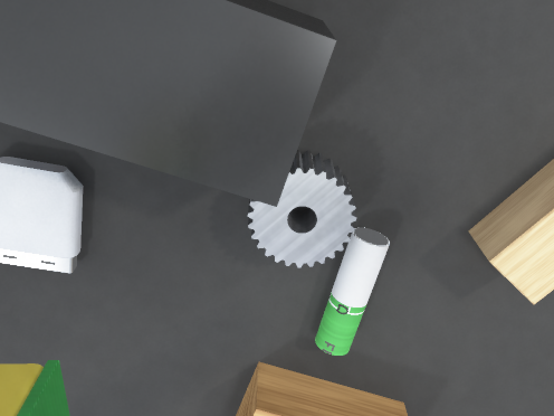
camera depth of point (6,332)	234 mm.
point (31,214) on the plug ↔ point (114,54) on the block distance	85 mm.
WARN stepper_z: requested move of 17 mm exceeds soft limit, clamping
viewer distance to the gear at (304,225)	199 mm.
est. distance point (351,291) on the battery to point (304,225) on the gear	32 mm.
